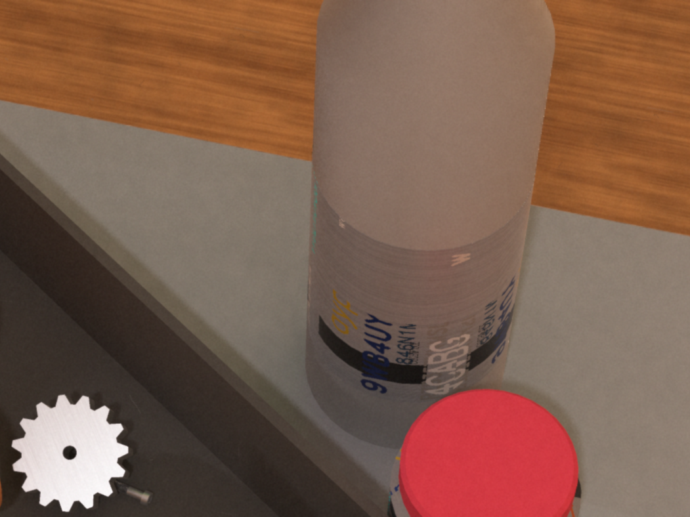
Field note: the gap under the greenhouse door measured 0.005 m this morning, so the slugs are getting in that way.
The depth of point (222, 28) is 2.334 m.
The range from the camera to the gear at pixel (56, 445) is 1.079 m.
